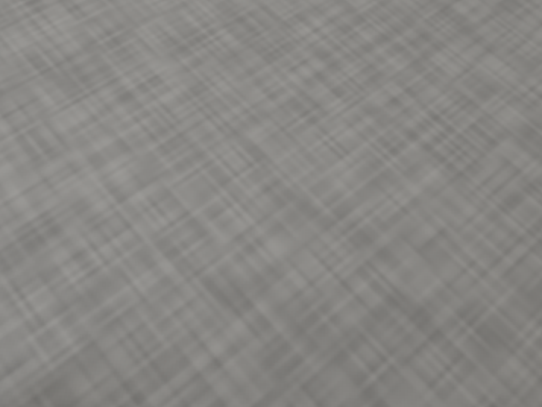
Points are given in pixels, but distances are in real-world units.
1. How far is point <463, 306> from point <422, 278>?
1.1 cm
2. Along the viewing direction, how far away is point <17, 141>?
16.8 cm
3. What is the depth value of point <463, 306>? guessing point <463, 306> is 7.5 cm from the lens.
15.3 cm
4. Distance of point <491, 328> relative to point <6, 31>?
14.8 cm
